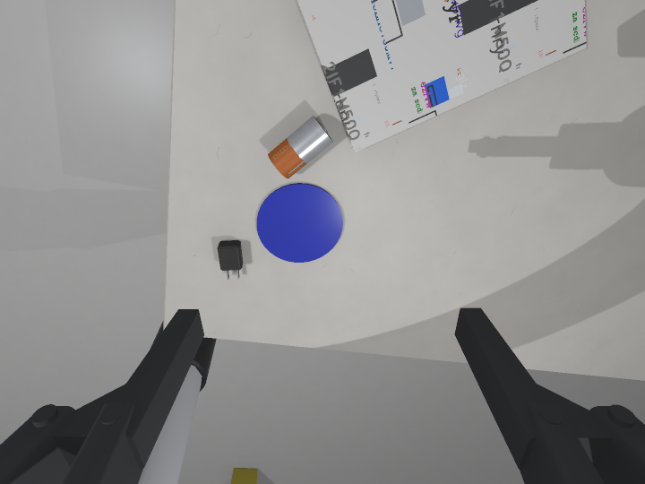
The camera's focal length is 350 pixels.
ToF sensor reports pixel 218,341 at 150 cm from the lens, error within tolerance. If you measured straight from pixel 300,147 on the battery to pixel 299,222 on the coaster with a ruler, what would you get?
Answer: approx. 11.4 cm
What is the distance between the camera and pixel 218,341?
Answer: 150 cm
